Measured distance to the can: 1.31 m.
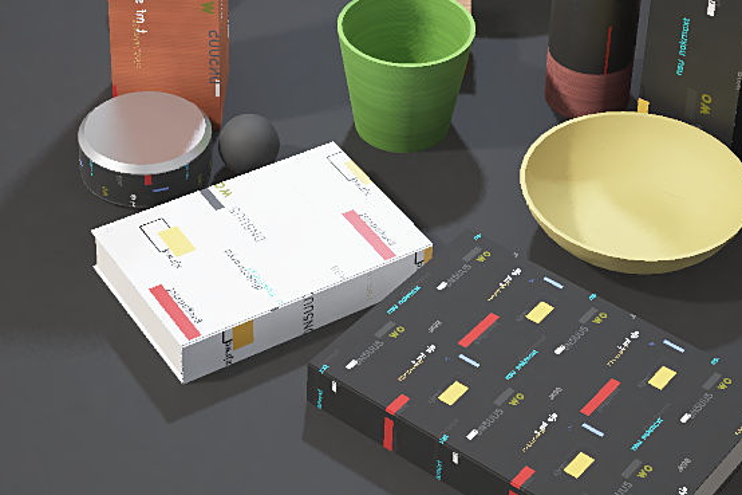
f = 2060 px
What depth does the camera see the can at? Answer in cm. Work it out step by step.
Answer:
Distance from the camera = 131.0 cm (your figure)
Answer: 131.0 cm
